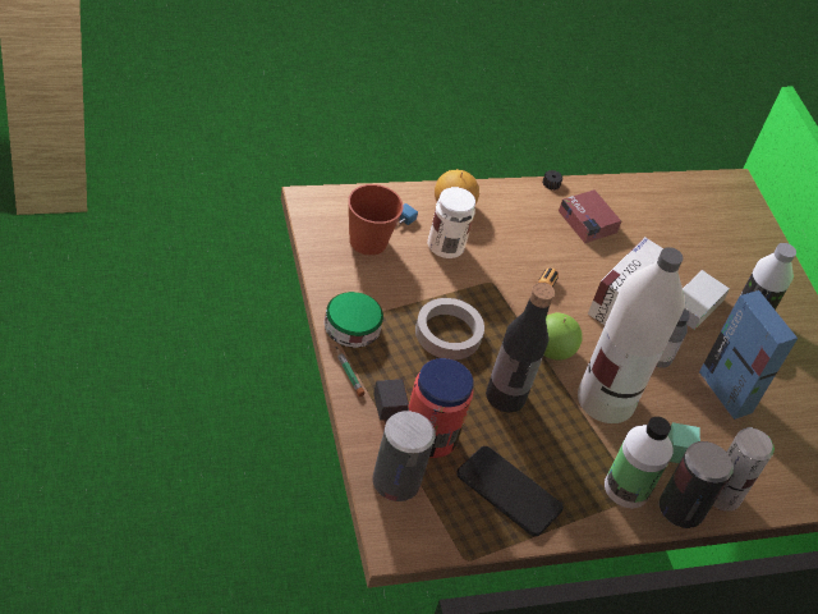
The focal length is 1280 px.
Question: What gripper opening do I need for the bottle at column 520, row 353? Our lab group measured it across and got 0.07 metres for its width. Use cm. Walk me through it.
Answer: Real size = 7.0 cm (from the question)
There's nothing to calculate: the width is 7.0 cm.
